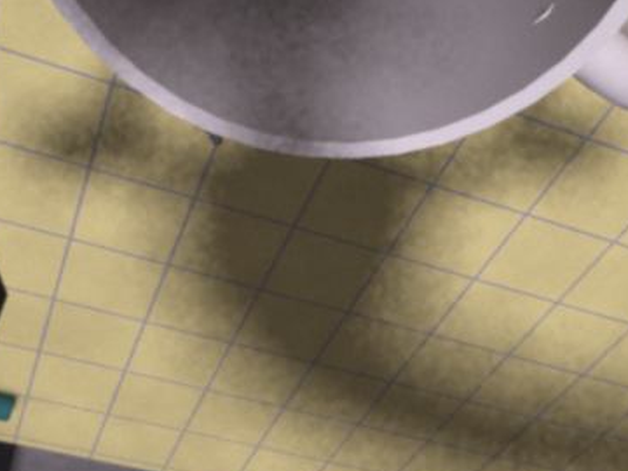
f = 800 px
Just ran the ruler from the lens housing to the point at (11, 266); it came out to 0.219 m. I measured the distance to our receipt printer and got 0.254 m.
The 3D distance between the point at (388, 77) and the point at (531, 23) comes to 0.02 m.
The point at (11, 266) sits 0.219 m from the camera.
